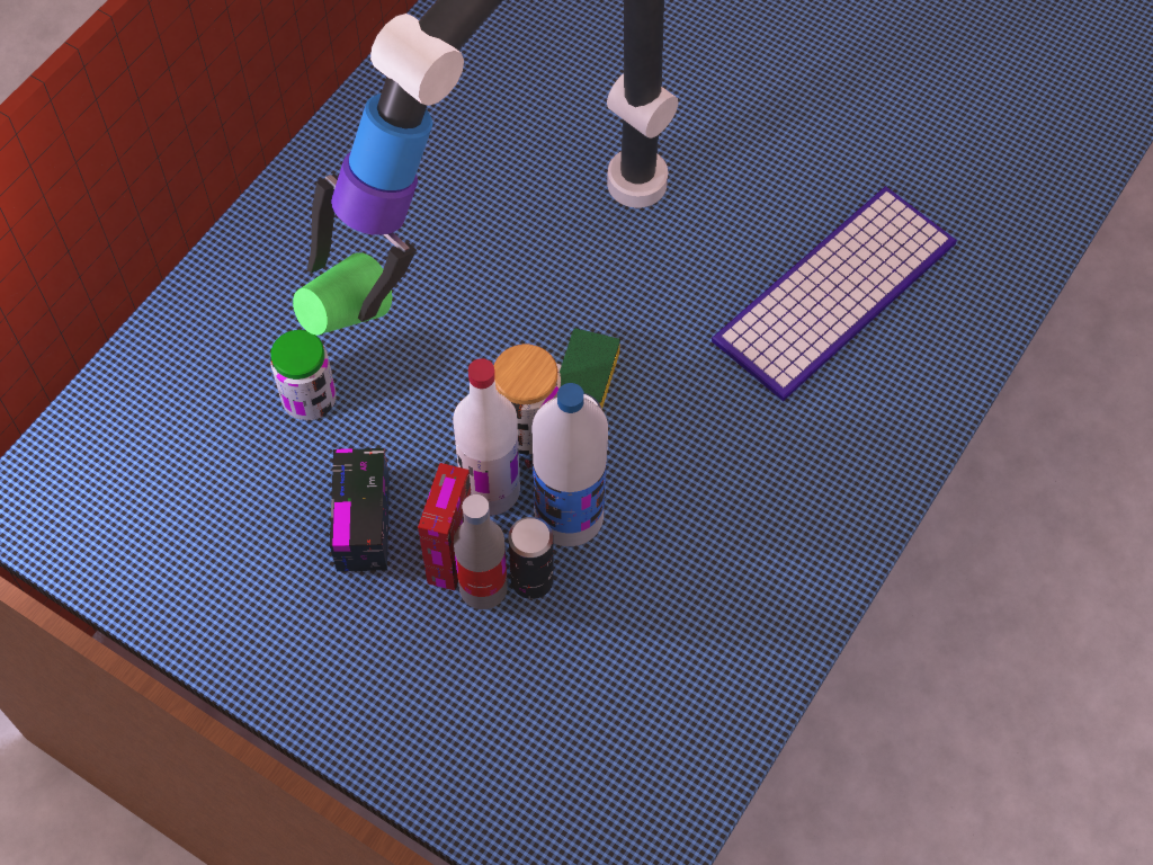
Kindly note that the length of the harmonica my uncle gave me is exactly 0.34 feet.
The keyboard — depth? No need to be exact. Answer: approx. 8 feet
